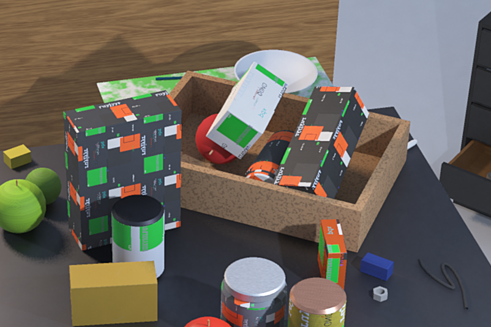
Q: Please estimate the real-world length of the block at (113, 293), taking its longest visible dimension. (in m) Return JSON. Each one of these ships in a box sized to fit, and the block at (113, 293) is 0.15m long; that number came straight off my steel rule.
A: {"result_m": 0.15}
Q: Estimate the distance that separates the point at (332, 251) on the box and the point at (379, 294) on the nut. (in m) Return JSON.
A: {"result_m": 0.12}
